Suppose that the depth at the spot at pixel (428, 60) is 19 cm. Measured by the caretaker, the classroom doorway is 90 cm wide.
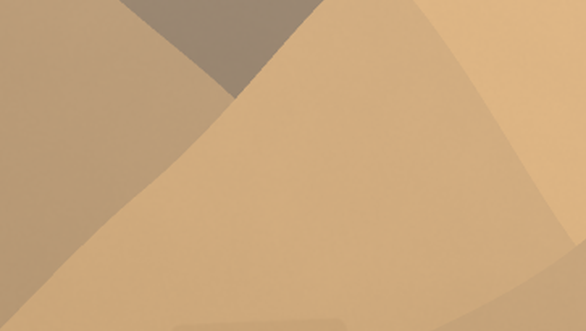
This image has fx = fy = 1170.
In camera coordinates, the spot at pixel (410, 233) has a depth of 19.3 cm.
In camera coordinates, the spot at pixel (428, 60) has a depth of 19 cm.
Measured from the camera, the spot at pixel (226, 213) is 18.9 cm away.
